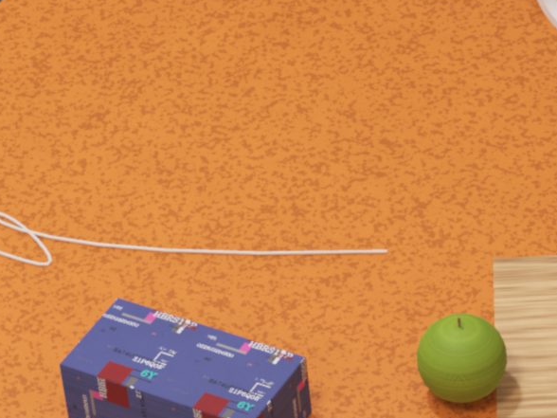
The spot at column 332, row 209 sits 3.16 metres from the camera.
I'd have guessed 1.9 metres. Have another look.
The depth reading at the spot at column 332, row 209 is 3.16 metres.
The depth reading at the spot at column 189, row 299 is 3.08 metres.
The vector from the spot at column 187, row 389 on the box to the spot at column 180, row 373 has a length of 0.02 metres.
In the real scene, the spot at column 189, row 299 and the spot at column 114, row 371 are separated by 0.18 metres, point to point.
